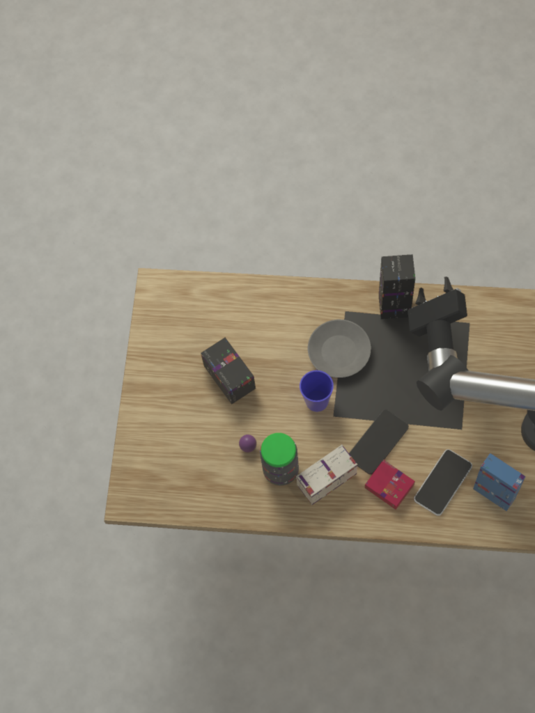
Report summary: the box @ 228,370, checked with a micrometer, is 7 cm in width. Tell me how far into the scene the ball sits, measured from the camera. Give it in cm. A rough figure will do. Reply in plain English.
The ball has a depth from the camera of 263 cm.
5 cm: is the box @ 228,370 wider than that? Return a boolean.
true
